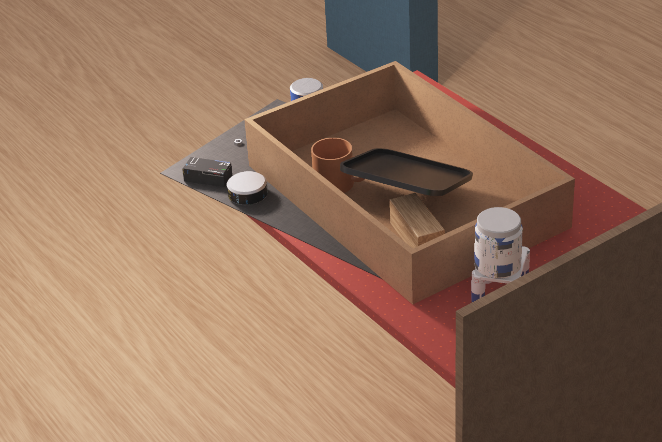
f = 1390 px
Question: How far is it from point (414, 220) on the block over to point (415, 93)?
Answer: 0.46 m.

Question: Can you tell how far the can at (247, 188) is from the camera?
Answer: 2.92 m.

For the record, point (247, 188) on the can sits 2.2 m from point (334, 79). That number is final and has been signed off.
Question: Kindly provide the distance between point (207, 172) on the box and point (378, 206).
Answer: 0.38 m.

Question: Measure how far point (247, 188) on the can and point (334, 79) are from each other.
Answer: 2.2 m.

